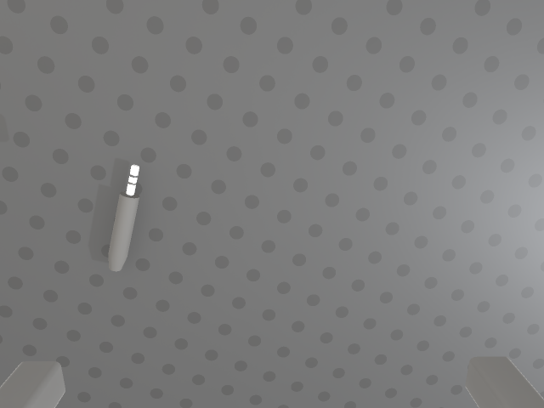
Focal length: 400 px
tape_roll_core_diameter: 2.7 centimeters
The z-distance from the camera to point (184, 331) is 21.1 centimeters.
